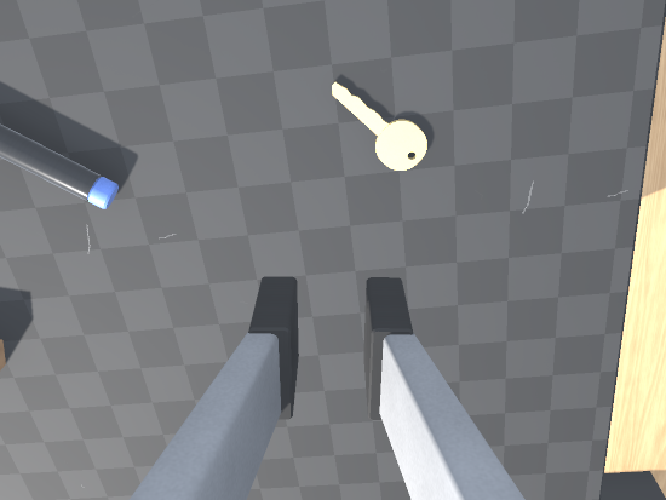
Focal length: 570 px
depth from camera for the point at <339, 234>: 297 millimeters
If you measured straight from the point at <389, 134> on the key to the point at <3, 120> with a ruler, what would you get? 186 millimeters
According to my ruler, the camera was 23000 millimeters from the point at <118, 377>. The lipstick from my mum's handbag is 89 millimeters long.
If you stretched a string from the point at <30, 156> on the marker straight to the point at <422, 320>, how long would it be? 215 millimeters
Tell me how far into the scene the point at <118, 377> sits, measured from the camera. I think there's been a mix-up: it looks like 346 millimeters, not 23000 millimeters.
